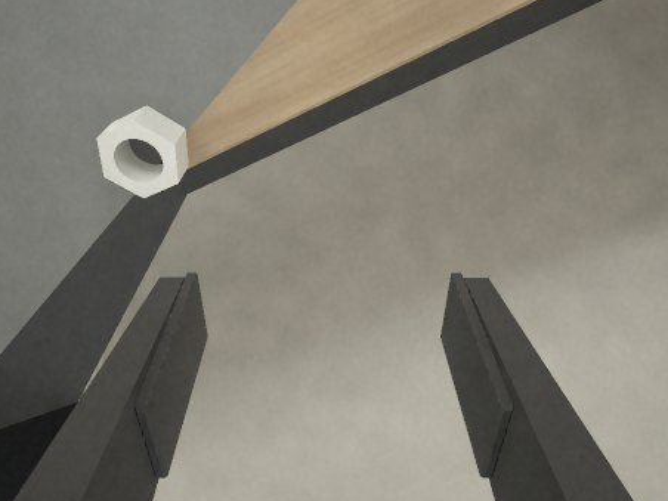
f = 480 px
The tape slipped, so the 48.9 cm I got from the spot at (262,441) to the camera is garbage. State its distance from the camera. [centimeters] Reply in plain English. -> Relative to the camera, the spot at (262,441) sits at a depth of 55 cm.
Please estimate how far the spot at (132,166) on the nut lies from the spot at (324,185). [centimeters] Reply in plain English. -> Between the spot at (132,166) on the nut and the spot at (324,185), the distance is 74.9 cm.
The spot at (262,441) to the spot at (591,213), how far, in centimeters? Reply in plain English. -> Between the spot at (262,441) and the spot at (591,213), the distance is 46.2 cm.
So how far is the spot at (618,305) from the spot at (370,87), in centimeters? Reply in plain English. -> From the spot at (618,305) to the spot at (370,87) it is 80 cm.
